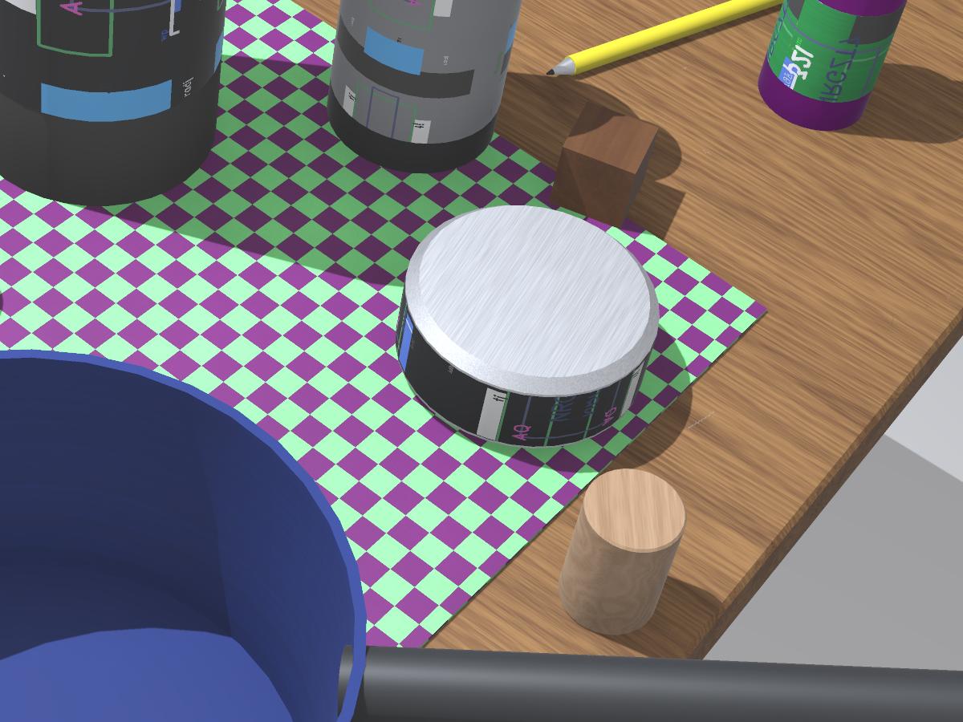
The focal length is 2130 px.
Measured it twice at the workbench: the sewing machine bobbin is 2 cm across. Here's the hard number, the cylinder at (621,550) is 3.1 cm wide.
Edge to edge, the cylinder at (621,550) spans 3.1 cm.
